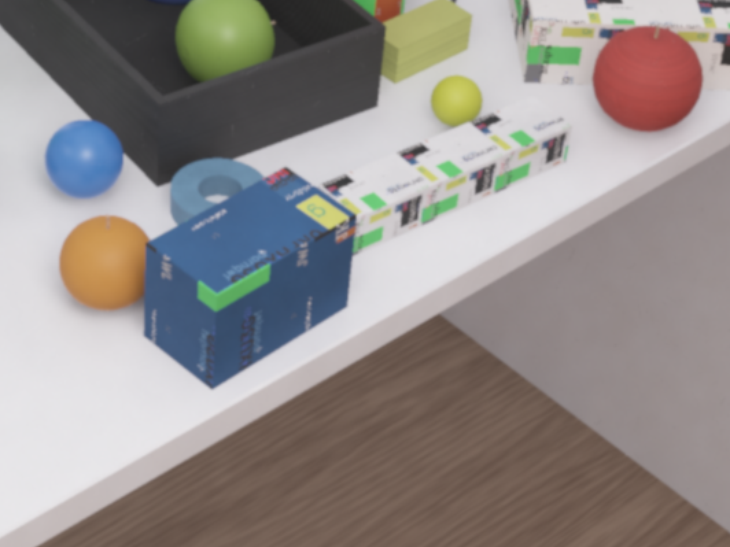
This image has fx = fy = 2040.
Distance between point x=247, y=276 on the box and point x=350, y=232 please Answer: 0.3 feet
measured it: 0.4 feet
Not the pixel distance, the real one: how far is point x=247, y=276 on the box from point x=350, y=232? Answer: 0.4 feet
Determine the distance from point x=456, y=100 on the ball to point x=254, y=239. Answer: 1.2 feet
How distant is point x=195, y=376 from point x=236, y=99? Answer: 1 foot
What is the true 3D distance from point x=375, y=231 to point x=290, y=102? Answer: 0.6 feet
